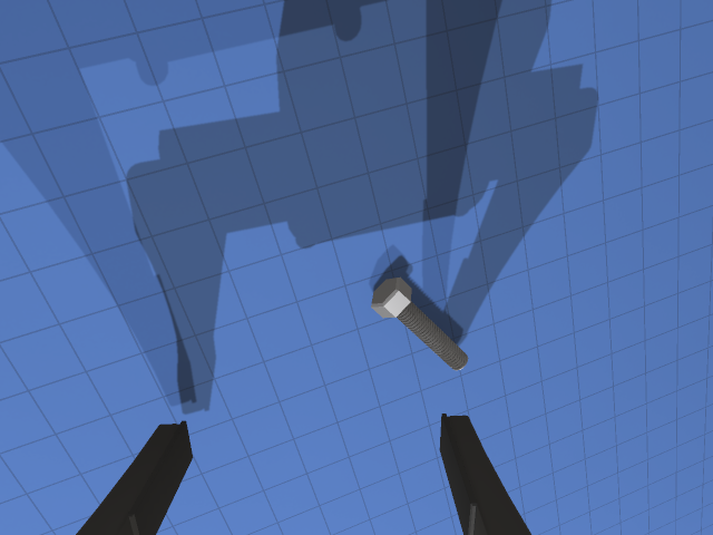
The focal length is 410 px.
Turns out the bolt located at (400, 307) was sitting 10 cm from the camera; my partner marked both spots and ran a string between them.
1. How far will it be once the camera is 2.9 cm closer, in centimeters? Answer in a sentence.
It works out to 7.1 cm.
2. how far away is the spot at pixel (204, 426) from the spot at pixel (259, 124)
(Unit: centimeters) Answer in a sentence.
The segment joining the spot at pixel (259, 124) and the spot at pixel (204, 426) has a length of 7.7 cm.
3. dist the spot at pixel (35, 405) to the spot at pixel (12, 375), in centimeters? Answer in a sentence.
The spot at pixel (35, 405) and the spot at pixel (12, 375) are 0.9 cm apart.
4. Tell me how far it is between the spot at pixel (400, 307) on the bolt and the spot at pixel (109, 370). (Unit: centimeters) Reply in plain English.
Straight-line distance, the spot at pixel (400, 307) on the bolt to the spot at pixel (109, 370): 7.1 cm.
